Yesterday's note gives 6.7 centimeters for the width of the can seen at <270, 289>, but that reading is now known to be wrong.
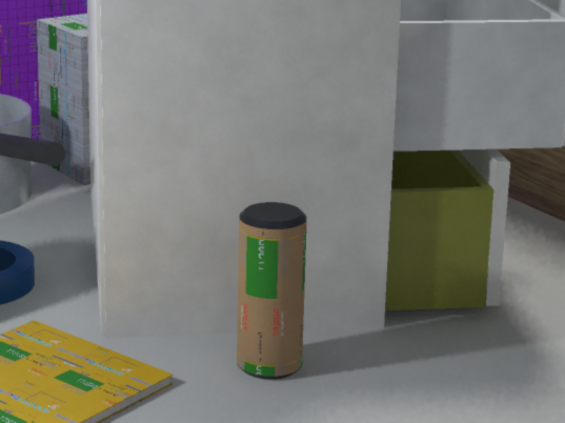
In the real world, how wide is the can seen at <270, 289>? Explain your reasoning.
Distance from the camera ~ 110.3 cm
Edge pixels: (238, 290), (304, 291)
Size in the image = sqrt((304 - 238)**2 + (291 - 290)**2) = 66 px
Focal length ~ 1400 px
True size = distance from the camera * size in the image / focal length = 110.3 * 66 / 1400 = 5.2 cm
